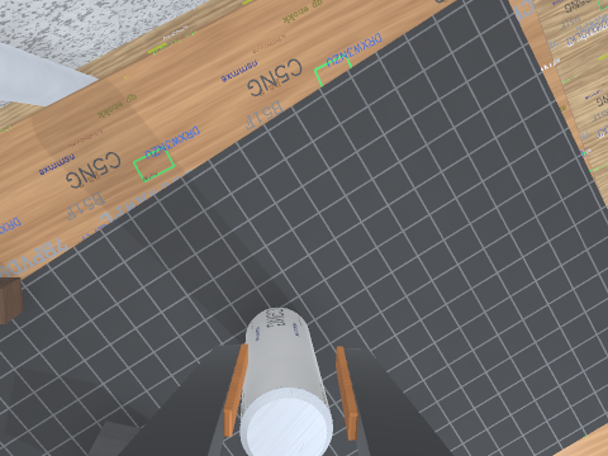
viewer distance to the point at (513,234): 0.395 metres
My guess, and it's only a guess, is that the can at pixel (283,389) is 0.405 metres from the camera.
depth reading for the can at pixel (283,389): 0.259 metres
